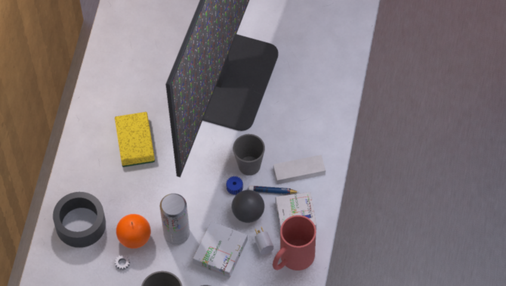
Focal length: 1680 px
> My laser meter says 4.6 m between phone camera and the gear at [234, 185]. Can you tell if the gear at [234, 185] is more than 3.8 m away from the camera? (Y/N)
Y
